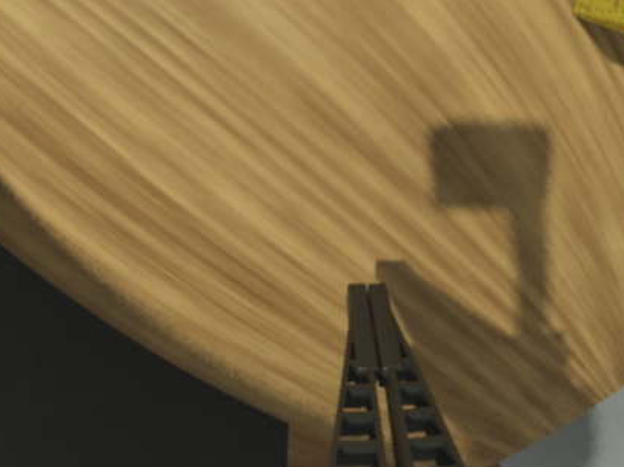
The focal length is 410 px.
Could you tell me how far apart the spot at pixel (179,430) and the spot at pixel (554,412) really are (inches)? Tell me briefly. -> 16.2in
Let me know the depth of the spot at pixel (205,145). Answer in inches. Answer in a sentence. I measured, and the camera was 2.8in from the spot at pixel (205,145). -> The camera is 2.8in from the spot at pixel (205,145).
